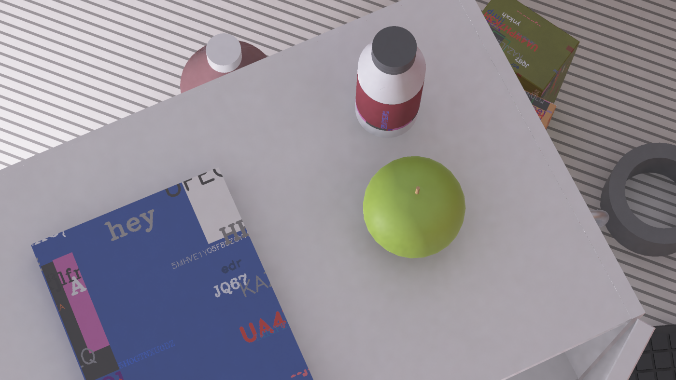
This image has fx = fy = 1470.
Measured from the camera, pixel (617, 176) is 150.5 cm away.
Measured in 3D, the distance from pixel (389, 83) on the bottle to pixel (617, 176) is 57.1 cm.
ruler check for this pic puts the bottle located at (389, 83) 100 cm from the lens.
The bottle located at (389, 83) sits 100 cm from the camera.
